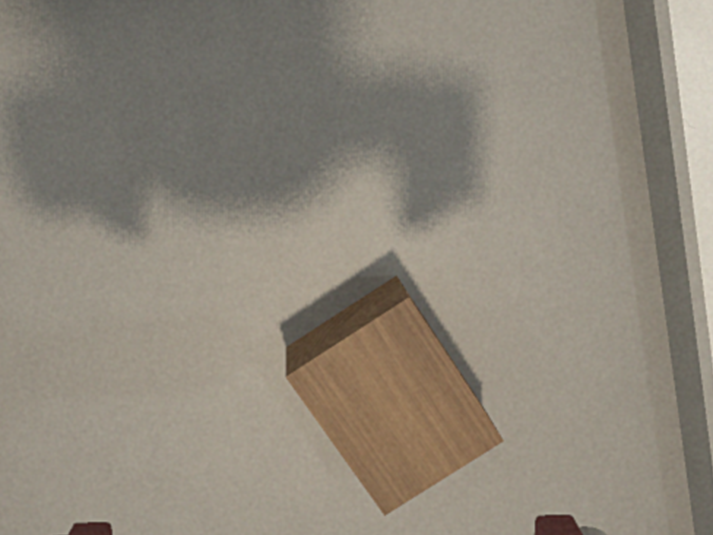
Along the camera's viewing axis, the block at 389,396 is 26.1 cm out.
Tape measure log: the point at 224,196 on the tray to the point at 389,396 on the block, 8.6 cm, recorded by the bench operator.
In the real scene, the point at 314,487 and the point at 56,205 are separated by 13.5 cm, point to point.
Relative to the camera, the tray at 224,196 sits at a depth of 27.4 cm.
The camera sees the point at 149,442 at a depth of 29.1 cm.
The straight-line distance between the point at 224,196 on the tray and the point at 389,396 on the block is 8.6 cm.
